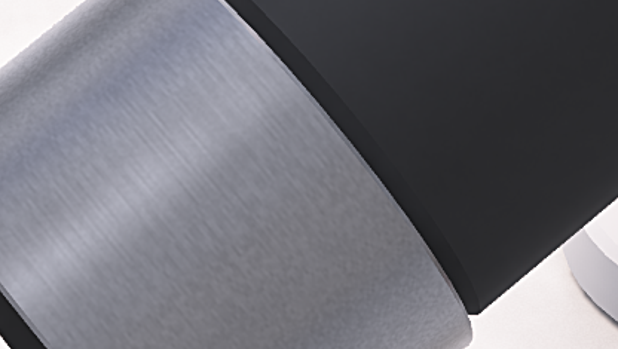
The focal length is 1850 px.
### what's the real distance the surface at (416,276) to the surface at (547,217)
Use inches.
0.9

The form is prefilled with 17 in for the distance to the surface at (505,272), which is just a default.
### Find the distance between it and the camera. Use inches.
10.5

